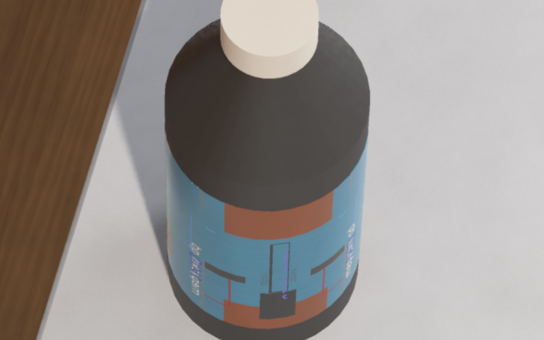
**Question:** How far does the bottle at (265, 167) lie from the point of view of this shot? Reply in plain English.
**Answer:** 1195mm, roughly.

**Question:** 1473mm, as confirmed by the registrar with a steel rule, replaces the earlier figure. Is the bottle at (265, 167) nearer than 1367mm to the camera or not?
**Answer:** No

